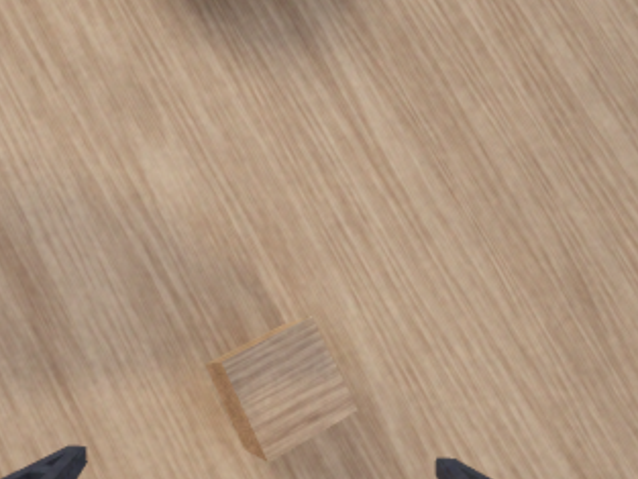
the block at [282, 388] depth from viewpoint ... 0.18 m.
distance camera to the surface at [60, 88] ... 0.21 m.
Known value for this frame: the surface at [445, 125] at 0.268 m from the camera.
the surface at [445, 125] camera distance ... 0.268 m.
